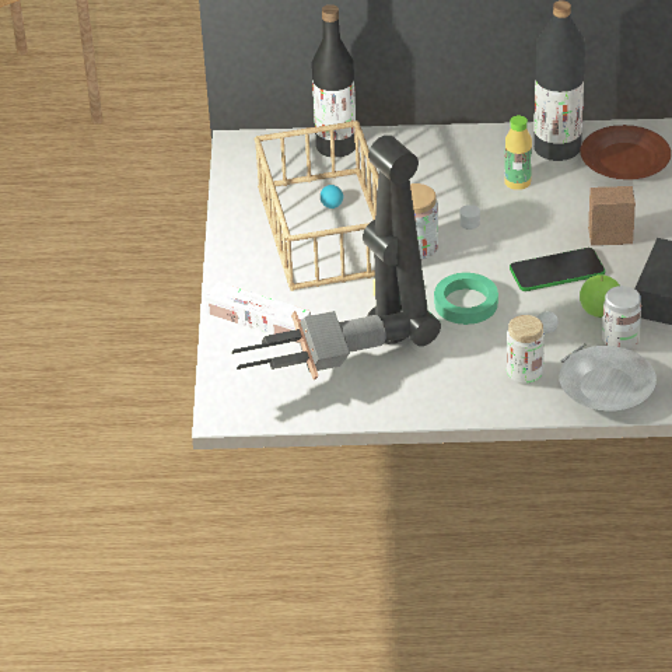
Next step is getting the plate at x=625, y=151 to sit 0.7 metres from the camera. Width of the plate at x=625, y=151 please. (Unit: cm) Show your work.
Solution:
Depth ≈ 429.1 cm
Opposite edges: (580, 151), (669, 151)
Apparent size = 669 − 580 = 89 px
Focal length ≈ 2330 px
Physical size = depth × apparent size ÷ focal length = 429.1 × 89 ÷ 2330 = 16.4 cm
